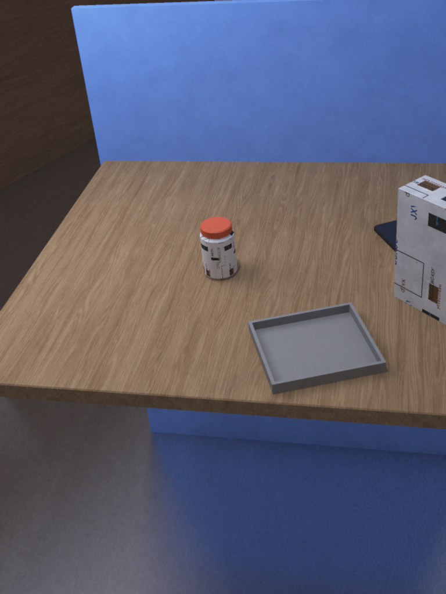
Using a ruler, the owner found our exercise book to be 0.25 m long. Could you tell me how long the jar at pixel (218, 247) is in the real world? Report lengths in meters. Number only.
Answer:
0.11
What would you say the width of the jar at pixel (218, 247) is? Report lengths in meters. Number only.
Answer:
0.06
